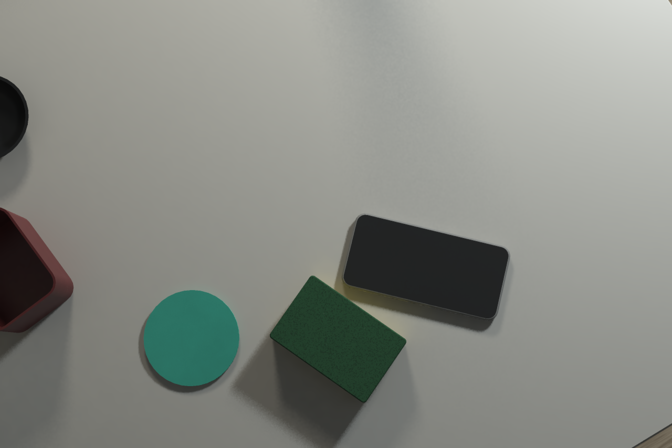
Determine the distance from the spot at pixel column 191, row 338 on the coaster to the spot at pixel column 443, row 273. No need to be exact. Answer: 0.24 meters
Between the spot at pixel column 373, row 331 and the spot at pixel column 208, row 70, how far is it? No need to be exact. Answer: 0.3 meters
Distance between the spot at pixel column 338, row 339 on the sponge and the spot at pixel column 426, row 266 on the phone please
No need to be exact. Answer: 0.11 meters
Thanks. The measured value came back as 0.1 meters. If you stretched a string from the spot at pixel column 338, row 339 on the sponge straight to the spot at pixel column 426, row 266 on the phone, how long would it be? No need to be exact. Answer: 0.1 meters
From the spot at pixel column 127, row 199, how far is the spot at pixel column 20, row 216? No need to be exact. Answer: 0.09 meters
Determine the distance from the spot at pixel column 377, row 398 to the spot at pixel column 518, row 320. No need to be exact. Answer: 0.14 meters
